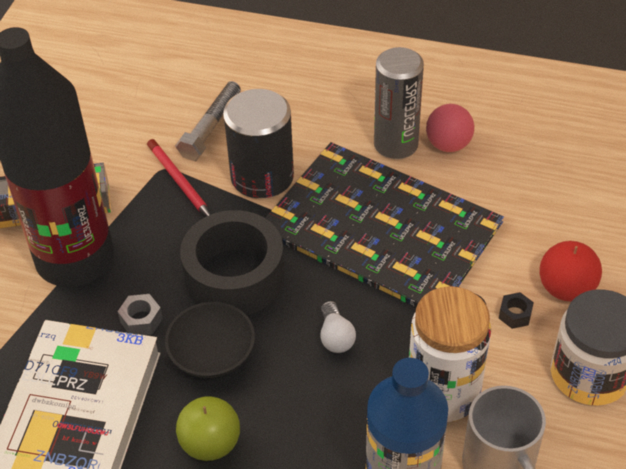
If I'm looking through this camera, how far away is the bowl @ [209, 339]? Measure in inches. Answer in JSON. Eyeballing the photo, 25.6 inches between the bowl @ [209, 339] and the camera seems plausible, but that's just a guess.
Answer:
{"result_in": 47.1}
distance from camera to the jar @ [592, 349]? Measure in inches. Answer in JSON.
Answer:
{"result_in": 42.2}
